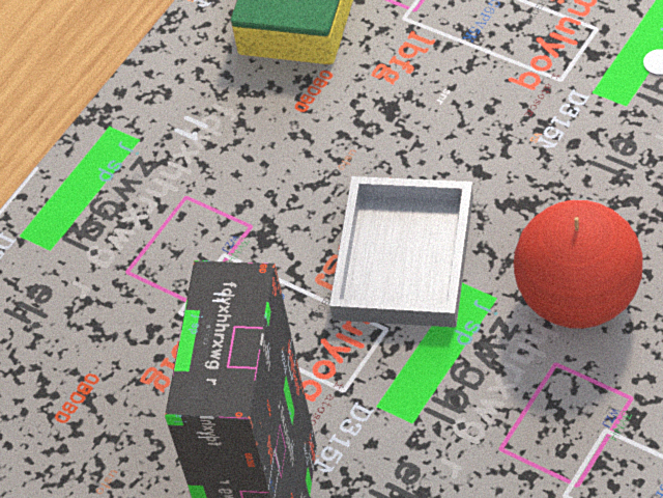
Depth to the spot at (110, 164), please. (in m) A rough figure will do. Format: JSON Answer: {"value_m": 1.42}
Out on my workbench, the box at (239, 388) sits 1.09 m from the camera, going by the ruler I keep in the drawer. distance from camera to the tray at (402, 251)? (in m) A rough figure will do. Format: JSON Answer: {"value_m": 1.36}
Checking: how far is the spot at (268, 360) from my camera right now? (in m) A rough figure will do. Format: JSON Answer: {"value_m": 1.12}
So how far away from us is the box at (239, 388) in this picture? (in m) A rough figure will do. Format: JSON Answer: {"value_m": 1.09}
